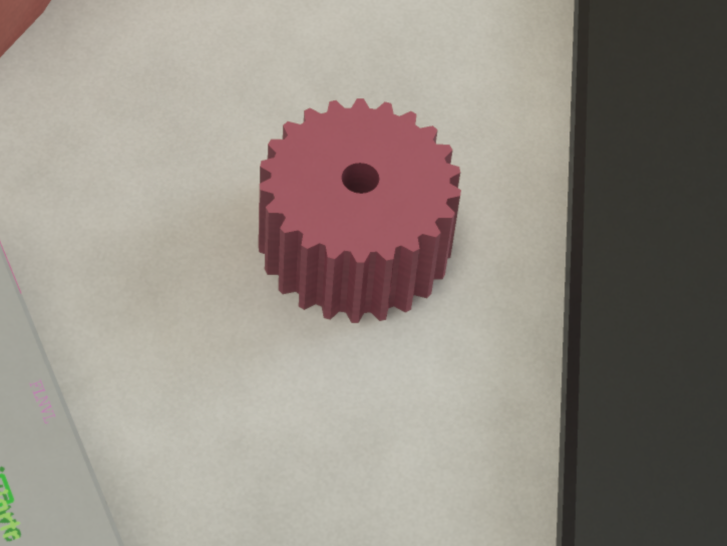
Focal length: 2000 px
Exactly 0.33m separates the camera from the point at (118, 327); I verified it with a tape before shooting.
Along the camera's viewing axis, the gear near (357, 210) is 0.323m out.
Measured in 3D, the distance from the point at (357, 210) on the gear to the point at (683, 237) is 0.055m.
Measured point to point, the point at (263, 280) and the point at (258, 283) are 0.001m apart.
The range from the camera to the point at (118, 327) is 0.33m.
